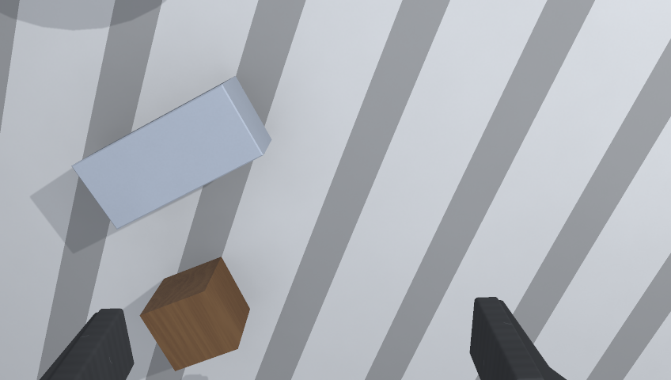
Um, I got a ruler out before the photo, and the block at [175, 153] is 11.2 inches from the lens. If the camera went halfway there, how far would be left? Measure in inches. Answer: 5.6 inches
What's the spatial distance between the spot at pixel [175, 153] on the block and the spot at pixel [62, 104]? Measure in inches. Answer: 3.6 inches
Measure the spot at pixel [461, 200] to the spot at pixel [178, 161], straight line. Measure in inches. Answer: 7.1 inches
